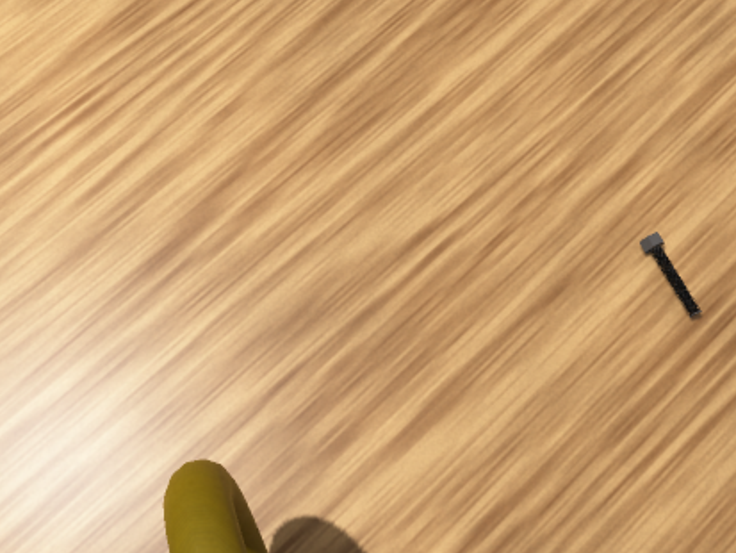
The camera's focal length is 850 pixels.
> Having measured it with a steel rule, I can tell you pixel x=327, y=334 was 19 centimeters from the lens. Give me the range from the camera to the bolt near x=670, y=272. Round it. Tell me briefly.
The distance from the camera to the bolt near x=670, y=272 is 19 centimeters.
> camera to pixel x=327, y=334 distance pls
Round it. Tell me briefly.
In camera coordinates, pixel x=327, y=334 has a depth of 19 centimeters.
